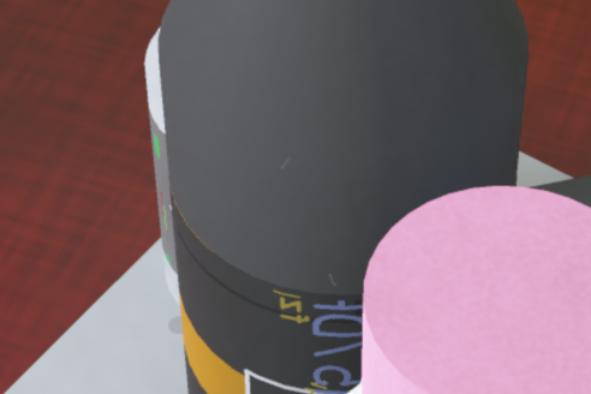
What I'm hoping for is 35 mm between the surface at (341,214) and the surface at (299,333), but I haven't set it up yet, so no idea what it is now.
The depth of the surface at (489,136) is 391 mm.
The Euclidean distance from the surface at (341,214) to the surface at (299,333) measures 40 mm.
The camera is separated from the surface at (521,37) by 400 mm.
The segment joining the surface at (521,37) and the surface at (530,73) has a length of 264 mm.
